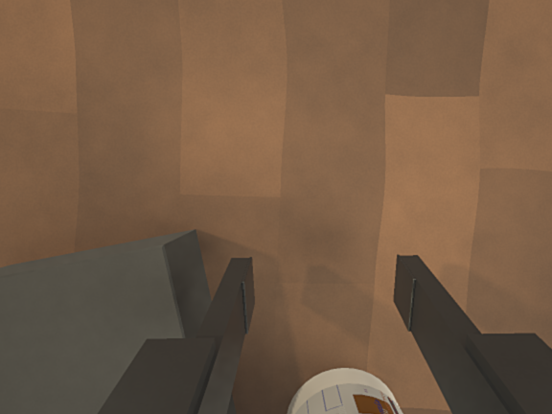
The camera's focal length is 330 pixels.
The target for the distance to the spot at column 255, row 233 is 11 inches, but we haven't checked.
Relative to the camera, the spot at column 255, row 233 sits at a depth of 7 inches.
